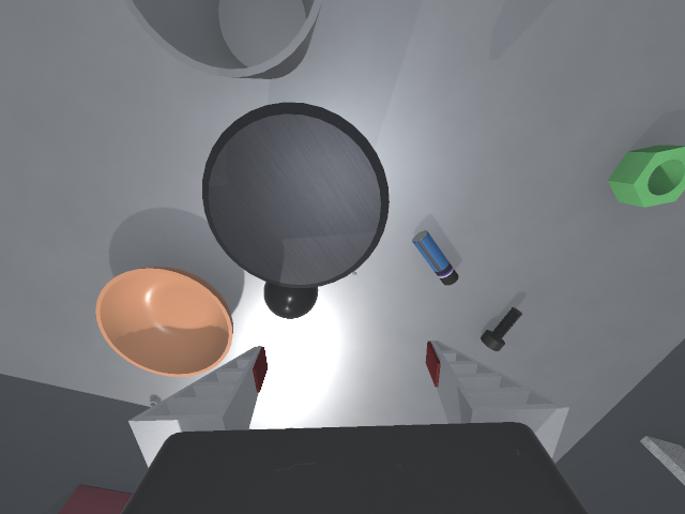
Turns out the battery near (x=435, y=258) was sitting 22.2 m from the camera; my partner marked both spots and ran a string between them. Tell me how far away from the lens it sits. About 22.2 cm, going by the photo. Is 22.2 m a typo?
